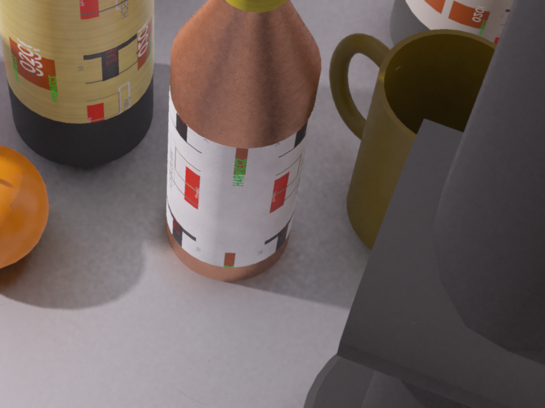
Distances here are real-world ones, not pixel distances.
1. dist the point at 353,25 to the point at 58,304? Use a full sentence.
Measured point to point, the point at 353,25 and the point at 58,304 are 24.5 centimeters apart.
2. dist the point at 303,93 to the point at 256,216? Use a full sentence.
The distance from the point at 303,93 to the point at 256,216 is 8.4 centimeters.
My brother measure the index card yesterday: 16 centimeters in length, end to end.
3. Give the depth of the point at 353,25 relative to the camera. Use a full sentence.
The z-distance from the camera to the point at 353,25 is 72.6 centimeters.
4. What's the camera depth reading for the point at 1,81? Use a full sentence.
The camera is separated from the point at 1,81 by 68.3 centimeters.
